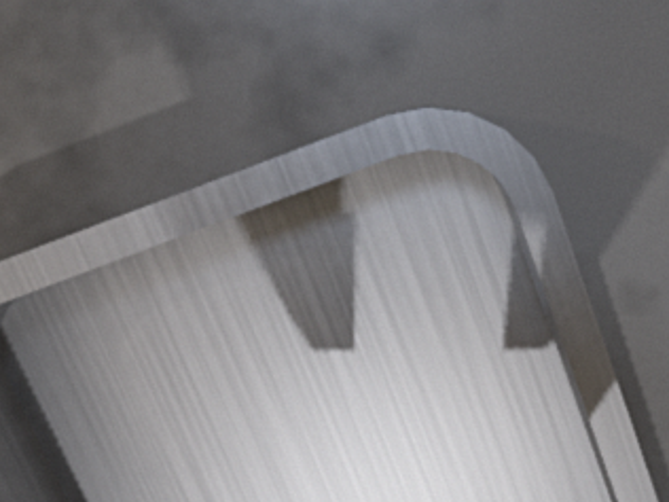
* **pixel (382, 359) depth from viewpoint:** 0.14m
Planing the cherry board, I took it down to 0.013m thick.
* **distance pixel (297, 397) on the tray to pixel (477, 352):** 0.03m
